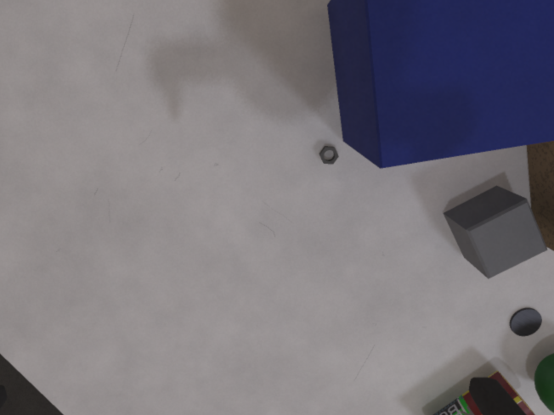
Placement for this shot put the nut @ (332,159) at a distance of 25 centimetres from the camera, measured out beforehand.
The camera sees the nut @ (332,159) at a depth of 25 centimetres.
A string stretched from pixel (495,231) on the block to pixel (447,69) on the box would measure 11.4 centimetres.
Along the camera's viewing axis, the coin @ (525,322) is 28.3 centimetres out.
